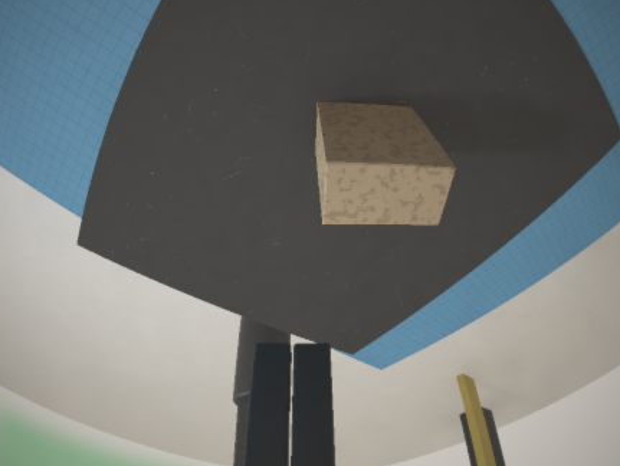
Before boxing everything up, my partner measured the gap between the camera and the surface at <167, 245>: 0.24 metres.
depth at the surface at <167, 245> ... 0.24 metres
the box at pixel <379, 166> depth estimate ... 0.127 metres
